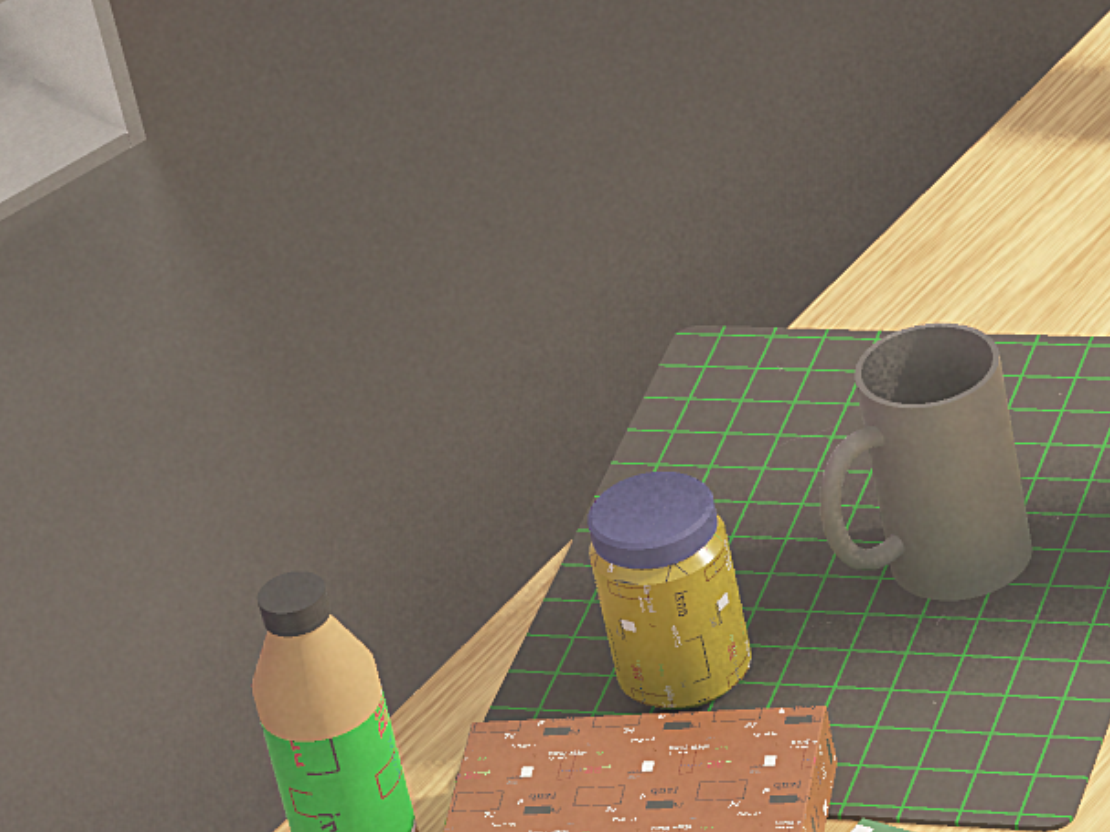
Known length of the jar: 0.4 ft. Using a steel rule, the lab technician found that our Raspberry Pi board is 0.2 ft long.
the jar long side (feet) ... 0.4
